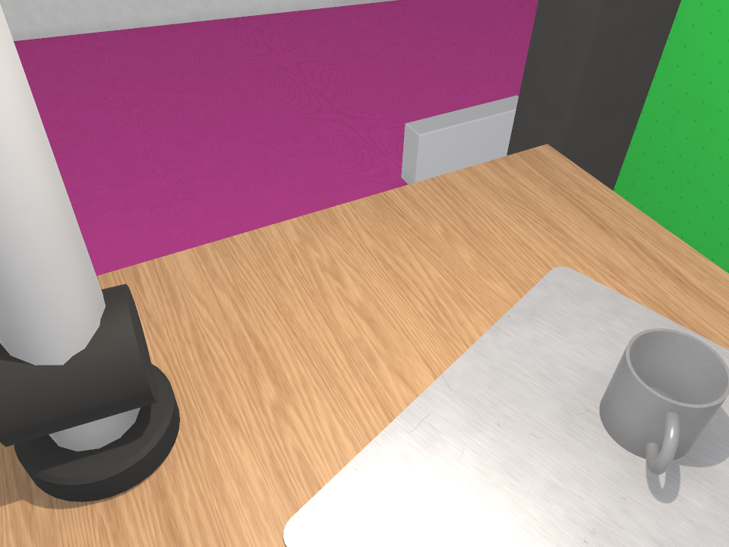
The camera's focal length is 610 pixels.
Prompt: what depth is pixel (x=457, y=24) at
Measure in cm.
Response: Looks like 326.4 cm.

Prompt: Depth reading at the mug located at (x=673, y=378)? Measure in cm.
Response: About 56.2 cm.

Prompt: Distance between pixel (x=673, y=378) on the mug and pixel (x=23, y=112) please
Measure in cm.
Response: Somewhere around 55.5 cm.

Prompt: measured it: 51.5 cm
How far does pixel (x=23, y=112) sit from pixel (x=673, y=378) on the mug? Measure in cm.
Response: Straight line: 51.5 cm.

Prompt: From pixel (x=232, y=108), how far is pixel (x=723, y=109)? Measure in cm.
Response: I get 187.8 cm.

